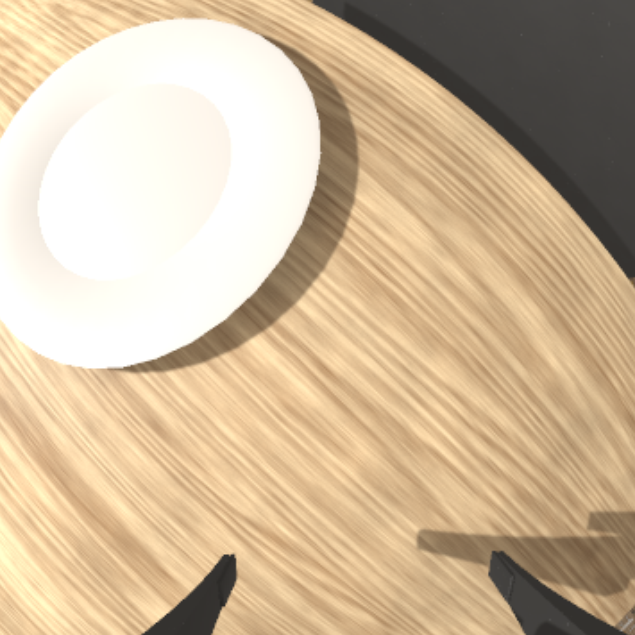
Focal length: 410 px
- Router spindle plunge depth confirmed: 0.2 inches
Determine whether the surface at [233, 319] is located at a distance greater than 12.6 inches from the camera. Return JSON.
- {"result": false}
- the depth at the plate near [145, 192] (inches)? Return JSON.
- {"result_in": 8.2}
